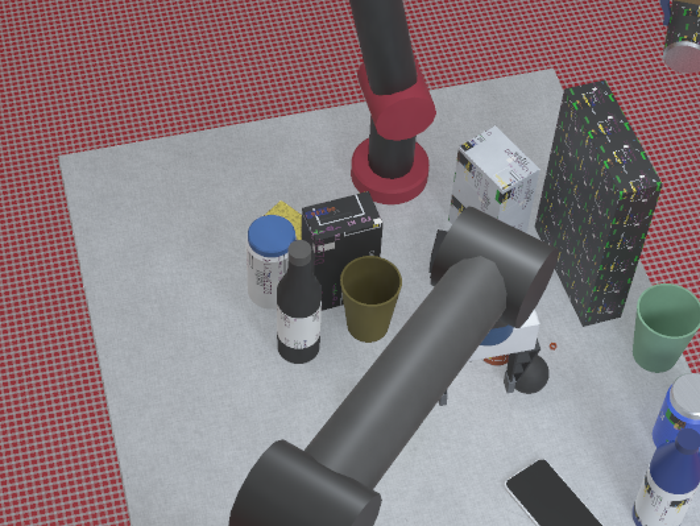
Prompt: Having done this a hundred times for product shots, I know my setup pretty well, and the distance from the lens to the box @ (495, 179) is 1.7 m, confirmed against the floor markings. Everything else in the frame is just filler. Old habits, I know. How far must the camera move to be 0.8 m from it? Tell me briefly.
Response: That would be 0.9 m.

